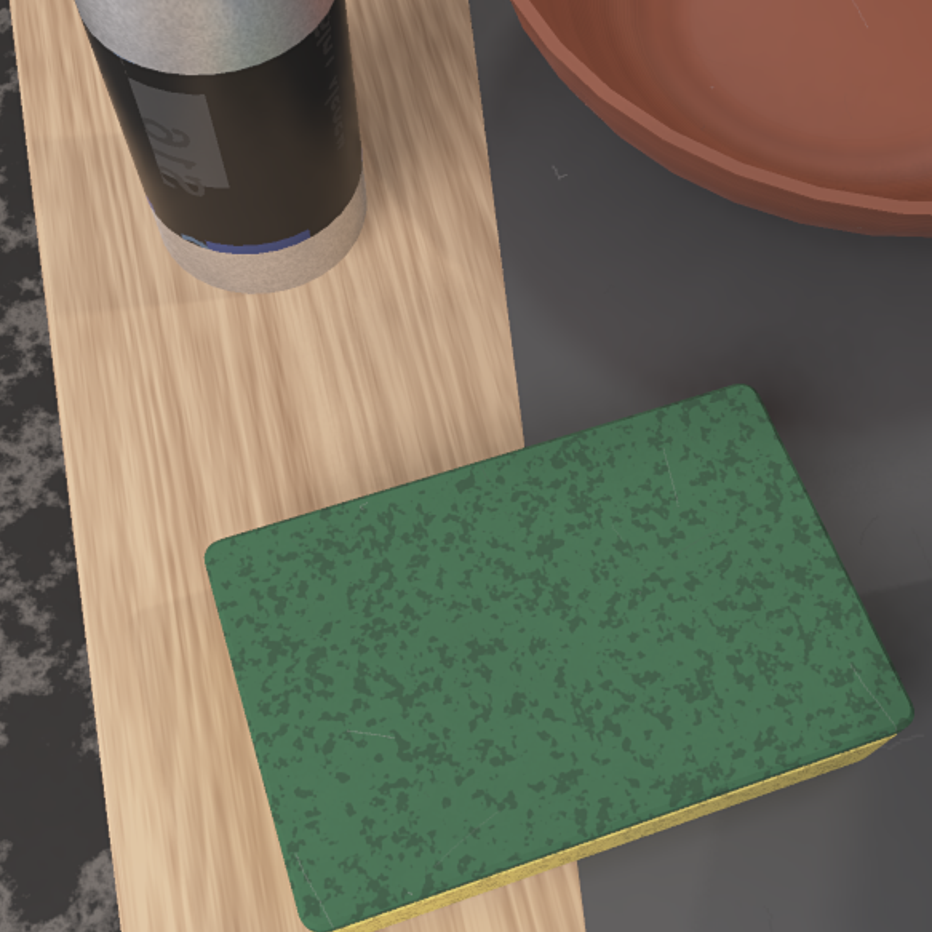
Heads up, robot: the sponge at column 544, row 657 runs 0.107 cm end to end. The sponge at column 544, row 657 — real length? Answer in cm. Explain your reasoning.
0.107 cm can't be right, so I'll go by the picture.
Distance ~ 21.2 cm
Opposite edges: (254, 750), (833, 547)
Size in pixels = sqrt((833 - 254)**2 + (750 - 547)**2) = 614 px
Focal length ~ 1230 px
Real size = distance * size in pixels / focal length = 21.2 * 614 / 1230 = 10.6 cm
